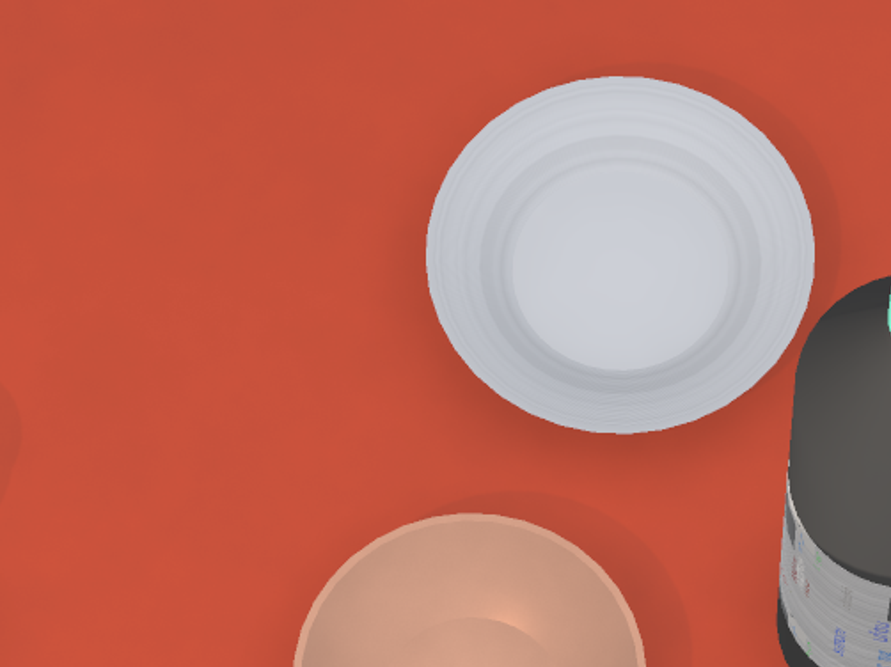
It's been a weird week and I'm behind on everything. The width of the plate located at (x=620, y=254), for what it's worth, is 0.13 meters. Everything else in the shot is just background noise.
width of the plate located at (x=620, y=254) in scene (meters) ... 0.13
